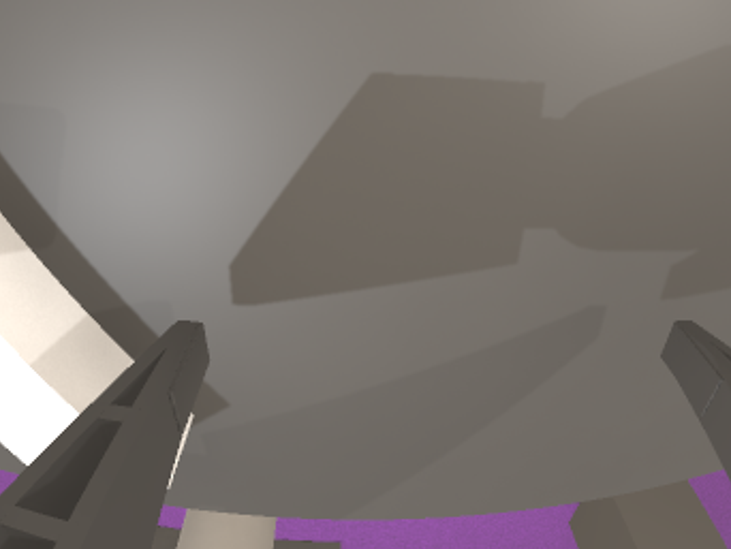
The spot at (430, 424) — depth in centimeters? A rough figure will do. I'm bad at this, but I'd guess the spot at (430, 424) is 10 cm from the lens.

It's 13 cm away.

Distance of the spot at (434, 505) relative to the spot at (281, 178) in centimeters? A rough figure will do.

Somewhere around 11 cm.

